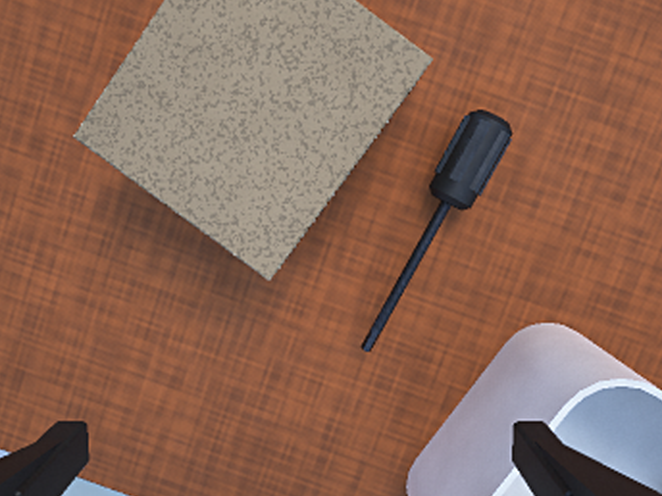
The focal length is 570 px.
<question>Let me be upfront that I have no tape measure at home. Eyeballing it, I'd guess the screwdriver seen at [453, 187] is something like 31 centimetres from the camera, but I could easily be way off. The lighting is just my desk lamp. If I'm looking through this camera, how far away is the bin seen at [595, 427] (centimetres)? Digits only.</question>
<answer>28.6</answer>
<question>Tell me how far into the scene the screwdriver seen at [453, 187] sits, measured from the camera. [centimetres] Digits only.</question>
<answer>25.5</answer>
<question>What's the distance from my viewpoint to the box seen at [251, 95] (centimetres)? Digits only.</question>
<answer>20.7</answer>
